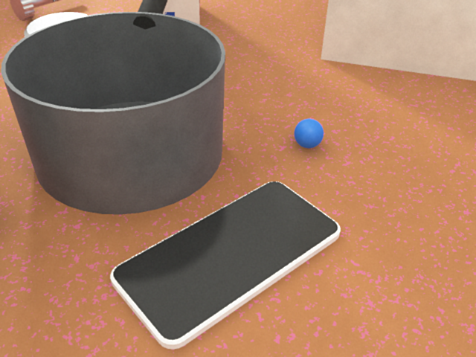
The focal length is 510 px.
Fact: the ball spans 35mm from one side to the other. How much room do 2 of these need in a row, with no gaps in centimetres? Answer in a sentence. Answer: That comes to 7 cm.
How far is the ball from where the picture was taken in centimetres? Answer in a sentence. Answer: Relative to the camera, the ball sits at a depth of 61.4 cm.
